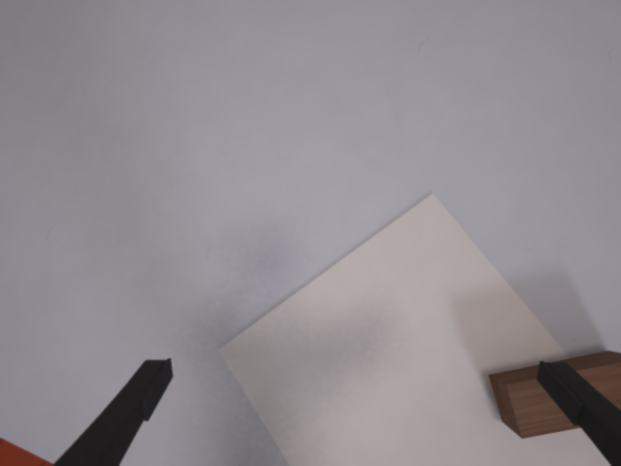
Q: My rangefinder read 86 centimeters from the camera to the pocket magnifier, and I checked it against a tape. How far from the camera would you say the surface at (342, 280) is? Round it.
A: 33 centimeters
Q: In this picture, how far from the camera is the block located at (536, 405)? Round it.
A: 27 centimeters
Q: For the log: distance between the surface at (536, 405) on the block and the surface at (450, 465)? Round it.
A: 8 centimeters
